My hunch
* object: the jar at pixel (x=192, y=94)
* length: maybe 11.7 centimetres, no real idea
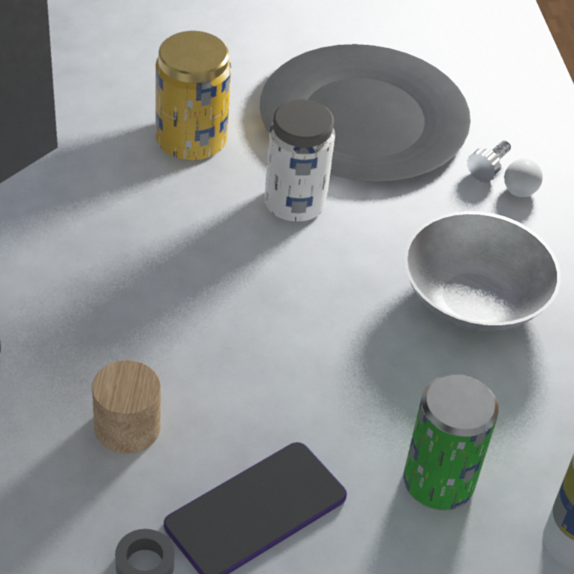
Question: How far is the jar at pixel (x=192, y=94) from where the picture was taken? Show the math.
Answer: Actual size ≈ 14.3 cm
Edge pixels: (193, 31), (193, 160)
Apparent size = 160 - 31 = 129 px
Focal length ≈ 1350 px
Distance from the camera = focal length * actual size / apparent size = 1350 * 14.3 / 129 = 149.7 cm
